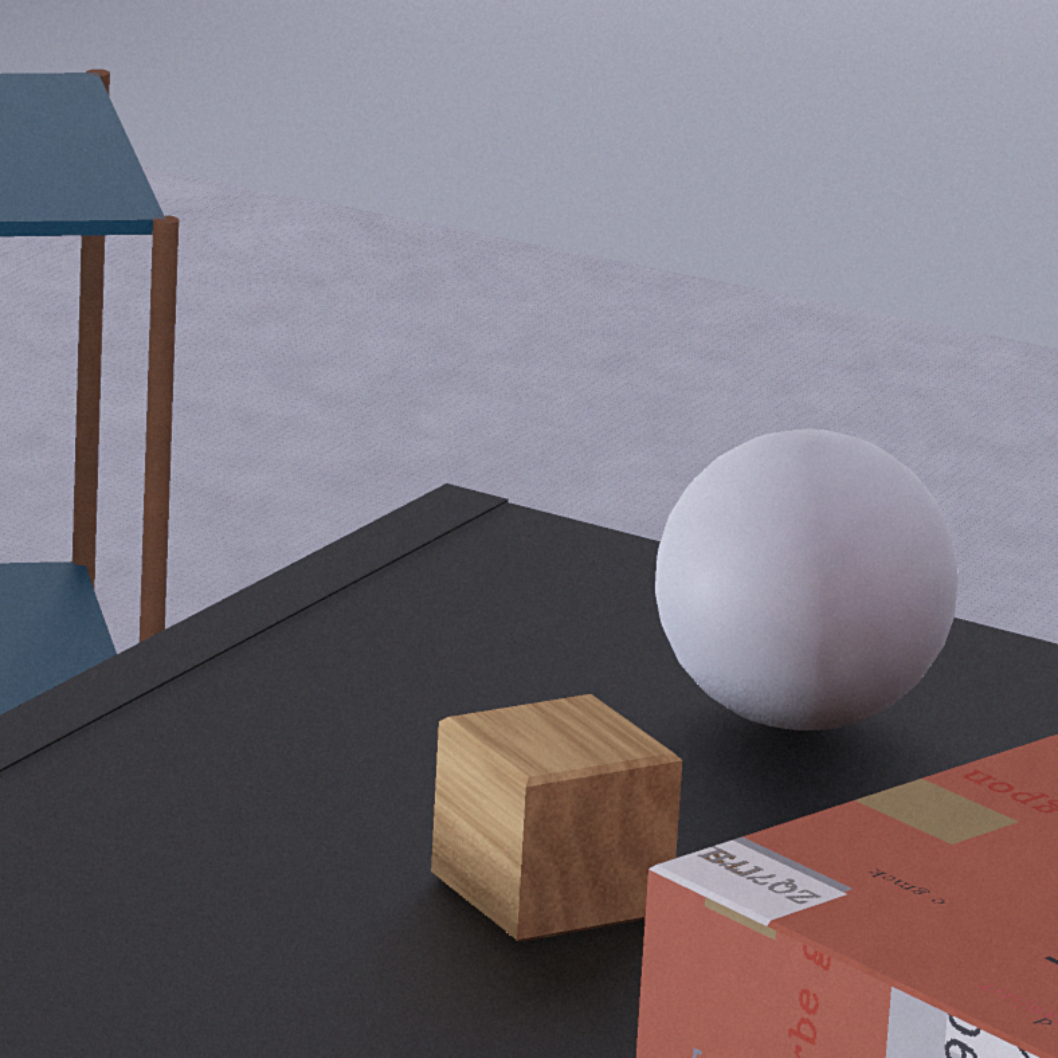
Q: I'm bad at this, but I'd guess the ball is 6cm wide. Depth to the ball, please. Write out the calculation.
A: True span: about 5.6 cm
Opposite edges: (655, 580), (956, 580)
Span in the image = 956 - 655 = 301 px
Focal length: about 5980 px
Depth = focal length * true span / span in the image = 5980 * 5.6 / 301 = 111.3 cm
